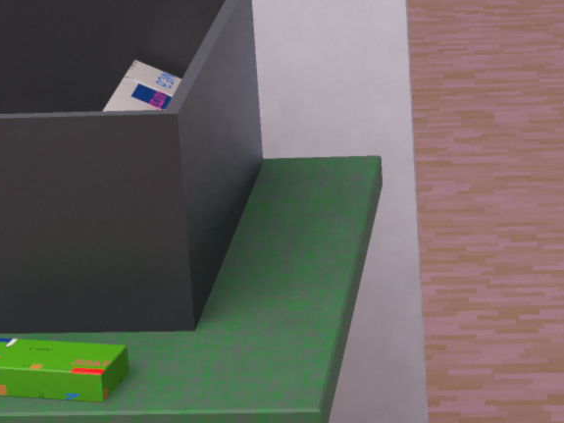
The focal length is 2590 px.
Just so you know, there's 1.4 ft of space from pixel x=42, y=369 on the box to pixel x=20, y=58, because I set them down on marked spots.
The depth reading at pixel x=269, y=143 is 6.7 ft.
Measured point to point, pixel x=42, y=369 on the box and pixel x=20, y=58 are 1.4 ft apart.
